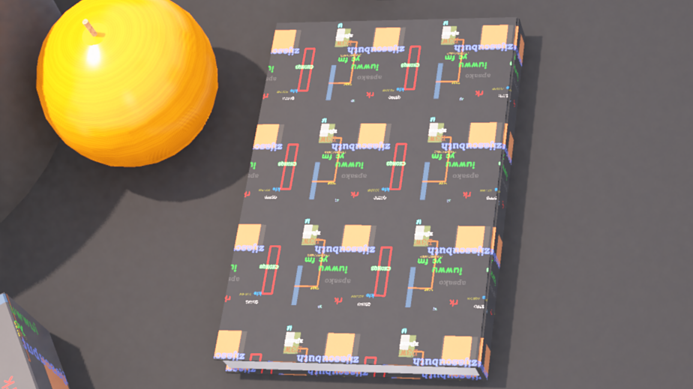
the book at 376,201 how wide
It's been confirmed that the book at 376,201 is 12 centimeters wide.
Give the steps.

Real span ≈ 12.0 cm (given)
Answer: 12.0 cm
